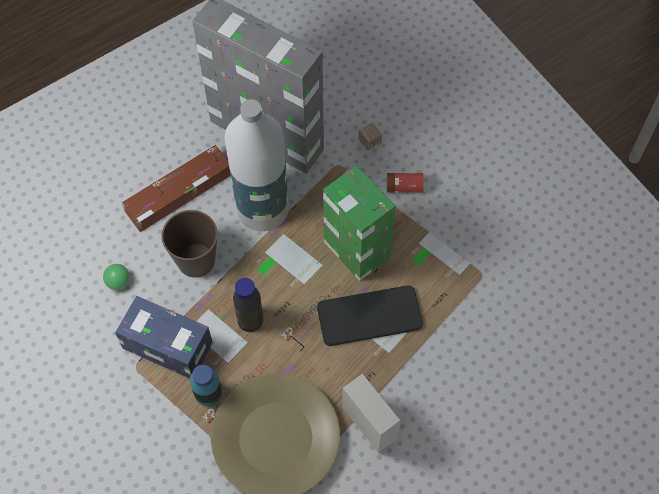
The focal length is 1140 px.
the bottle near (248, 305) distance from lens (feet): 5.7
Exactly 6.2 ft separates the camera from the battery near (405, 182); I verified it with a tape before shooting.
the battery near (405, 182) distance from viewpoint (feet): 6.2
